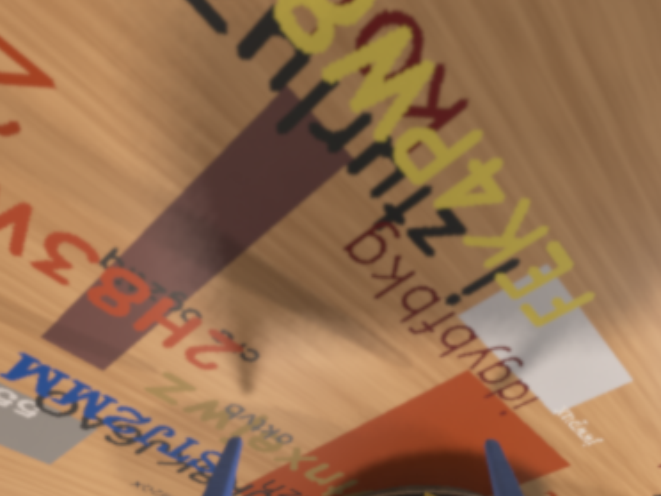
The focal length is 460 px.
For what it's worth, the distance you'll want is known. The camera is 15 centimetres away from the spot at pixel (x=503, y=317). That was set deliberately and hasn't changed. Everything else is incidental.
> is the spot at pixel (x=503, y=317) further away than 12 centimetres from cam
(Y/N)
Y
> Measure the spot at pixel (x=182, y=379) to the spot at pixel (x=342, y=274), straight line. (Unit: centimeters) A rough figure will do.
around 8 centimetres
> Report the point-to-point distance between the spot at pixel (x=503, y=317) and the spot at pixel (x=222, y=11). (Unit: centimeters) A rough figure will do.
around 12 centimetres
